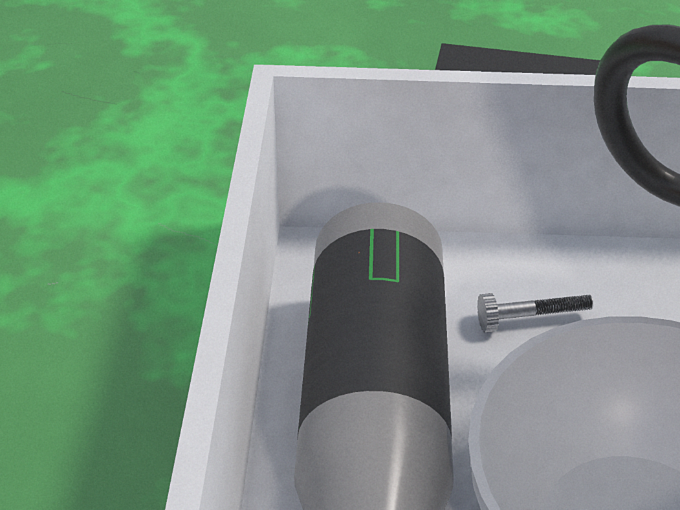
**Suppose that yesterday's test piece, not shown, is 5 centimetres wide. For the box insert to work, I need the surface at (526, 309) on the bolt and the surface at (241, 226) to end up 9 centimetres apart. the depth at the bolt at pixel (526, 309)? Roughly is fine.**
Around 39 centimetres.

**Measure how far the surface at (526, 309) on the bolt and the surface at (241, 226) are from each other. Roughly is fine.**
Around 12 centimetres.

